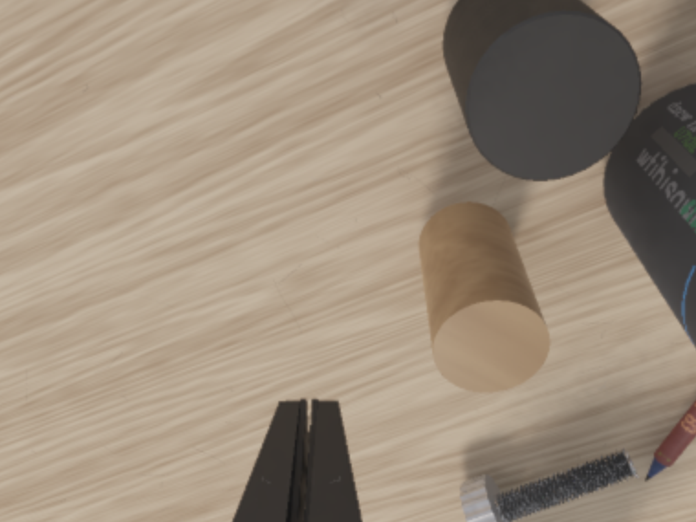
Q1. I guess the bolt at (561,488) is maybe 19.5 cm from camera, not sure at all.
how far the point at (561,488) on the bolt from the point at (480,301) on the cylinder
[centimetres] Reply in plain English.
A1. A straight line from the point at (561,488) on the bolt to the point at (480,301) on the cylinder would be 12.5 cm long.

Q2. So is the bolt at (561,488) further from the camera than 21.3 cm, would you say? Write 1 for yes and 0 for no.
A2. 1

